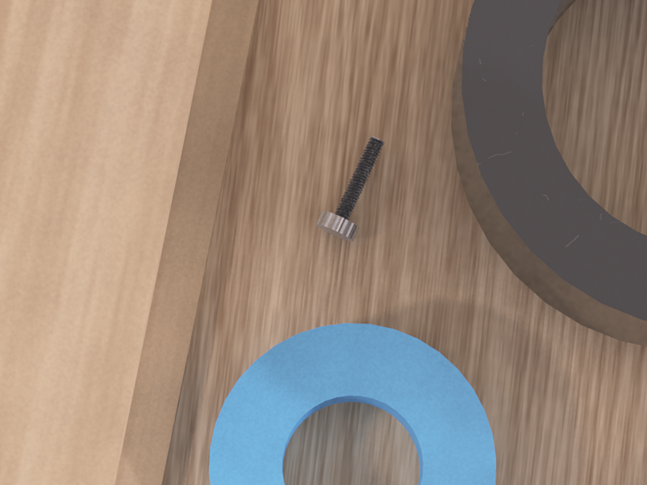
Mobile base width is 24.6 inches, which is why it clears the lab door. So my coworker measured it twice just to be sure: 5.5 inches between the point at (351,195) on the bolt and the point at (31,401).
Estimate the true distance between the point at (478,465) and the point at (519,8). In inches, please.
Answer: about 3.1 inches
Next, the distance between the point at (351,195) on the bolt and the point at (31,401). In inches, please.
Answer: 5.5 inches
